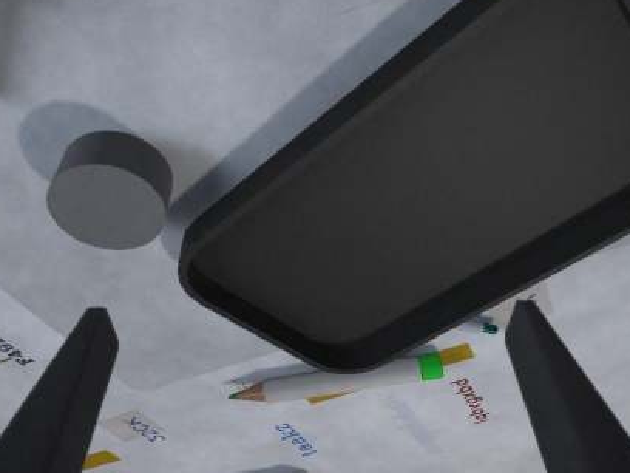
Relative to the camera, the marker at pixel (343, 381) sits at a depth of 0.34 meters.
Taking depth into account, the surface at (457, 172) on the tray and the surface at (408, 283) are 0.07 meters apart.
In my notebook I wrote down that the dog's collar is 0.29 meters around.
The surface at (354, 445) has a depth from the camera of 0.42 meters.
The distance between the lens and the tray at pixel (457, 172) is 0.24 meters.
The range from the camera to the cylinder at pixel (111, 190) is 0.22 meters.
